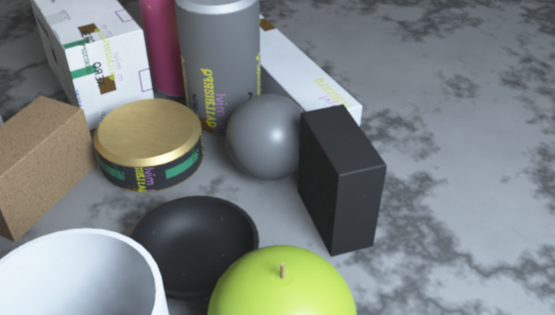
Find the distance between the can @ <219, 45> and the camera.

447 mm

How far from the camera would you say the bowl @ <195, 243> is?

413 mm

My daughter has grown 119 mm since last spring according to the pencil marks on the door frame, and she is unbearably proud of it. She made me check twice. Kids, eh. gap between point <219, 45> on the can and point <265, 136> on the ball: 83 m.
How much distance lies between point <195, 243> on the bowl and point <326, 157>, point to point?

114 mm

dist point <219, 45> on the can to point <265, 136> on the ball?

It looks closer to 83 mm, so I'd double-check that 83 m.

